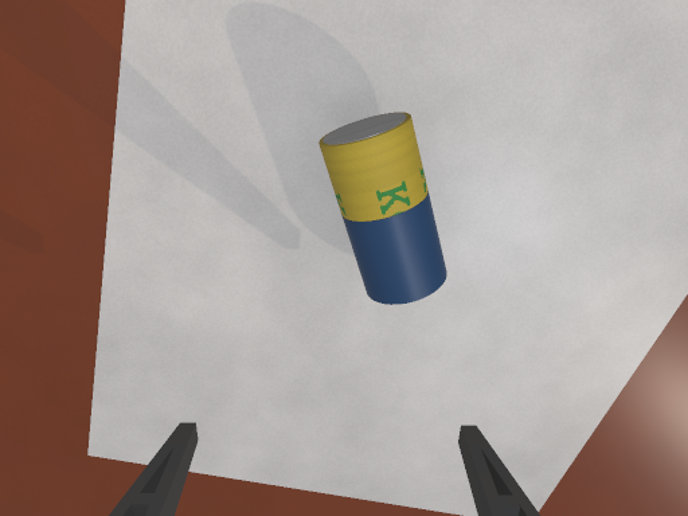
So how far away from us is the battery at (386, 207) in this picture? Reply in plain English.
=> Depth: 12.8 cm.
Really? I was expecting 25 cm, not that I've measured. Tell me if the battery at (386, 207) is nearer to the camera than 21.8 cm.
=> Yes.
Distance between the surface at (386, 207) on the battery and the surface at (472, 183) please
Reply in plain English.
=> About 4 cm apart.
